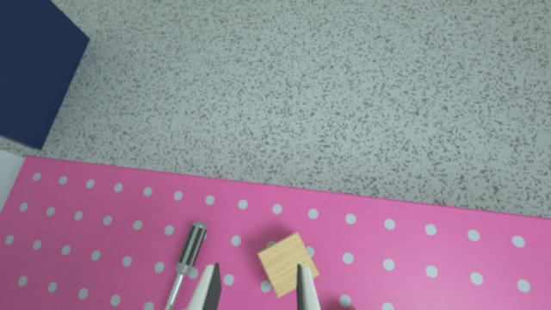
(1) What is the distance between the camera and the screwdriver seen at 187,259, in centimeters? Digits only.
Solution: 27
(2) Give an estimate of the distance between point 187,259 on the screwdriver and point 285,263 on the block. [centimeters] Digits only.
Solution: 10
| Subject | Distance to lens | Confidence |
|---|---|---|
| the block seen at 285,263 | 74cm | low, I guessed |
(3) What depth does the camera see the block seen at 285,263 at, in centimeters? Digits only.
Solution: 23
